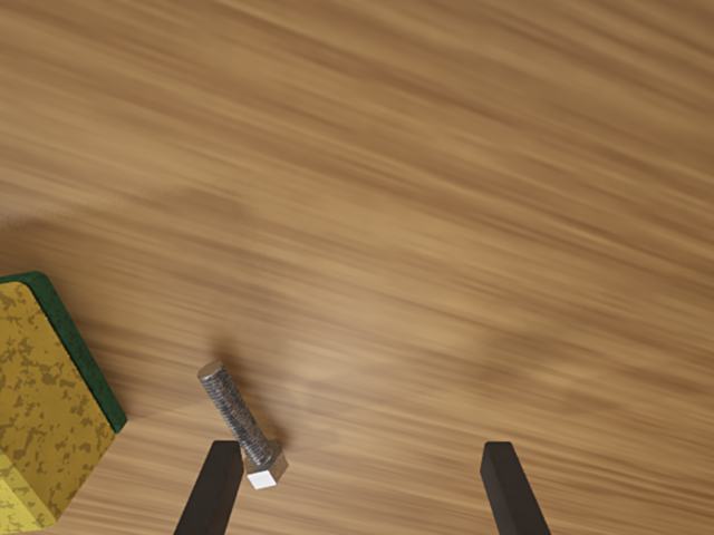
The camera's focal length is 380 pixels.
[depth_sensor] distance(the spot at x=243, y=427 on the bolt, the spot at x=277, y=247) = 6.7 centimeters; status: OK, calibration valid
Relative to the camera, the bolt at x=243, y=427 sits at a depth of 13.6 centimeters.
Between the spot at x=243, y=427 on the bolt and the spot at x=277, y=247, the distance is 6.7 centimeters.
